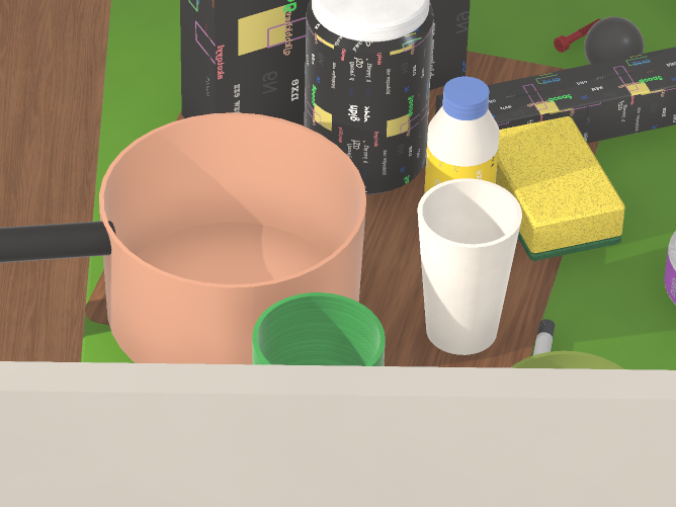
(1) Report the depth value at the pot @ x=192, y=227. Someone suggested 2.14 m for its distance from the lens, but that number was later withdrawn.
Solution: 2.04 m.
